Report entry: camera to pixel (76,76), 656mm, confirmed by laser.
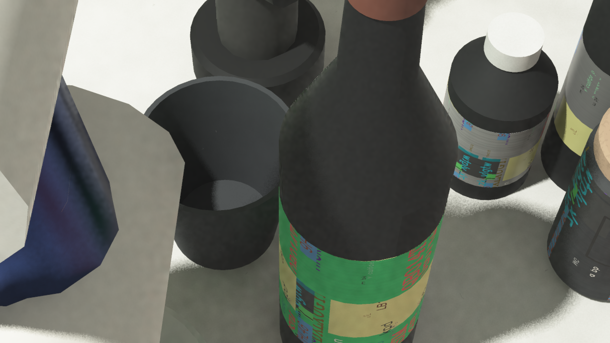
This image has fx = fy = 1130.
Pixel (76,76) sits 656mm from the camera.
